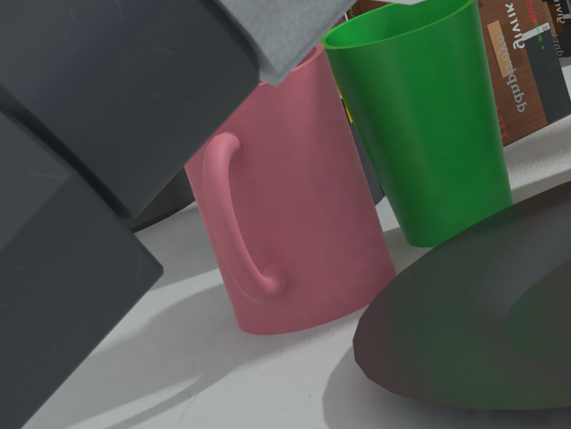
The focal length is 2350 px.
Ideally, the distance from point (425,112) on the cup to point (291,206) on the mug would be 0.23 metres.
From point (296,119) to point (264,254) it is 0.055 metres.
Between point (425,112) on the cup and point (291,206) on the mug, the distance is 0.076 metres.
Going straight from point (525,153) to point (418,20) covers 0.1 metres.
